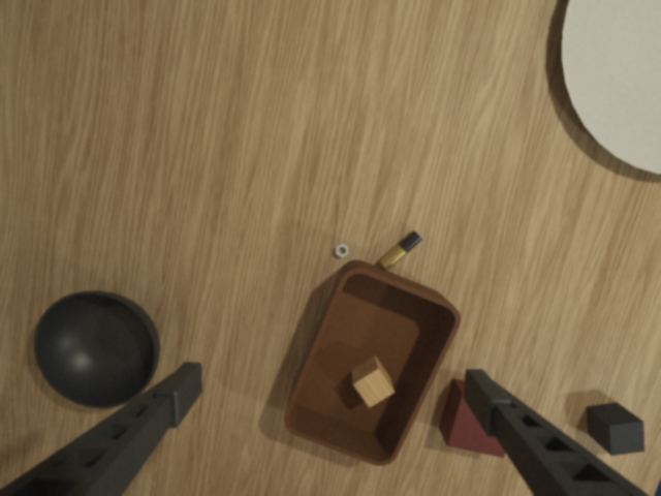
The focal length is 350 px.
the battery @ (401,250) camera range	38 cm
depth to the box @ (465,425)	39 cm
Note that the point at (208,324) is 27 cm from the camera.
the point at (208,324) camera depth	27 cm
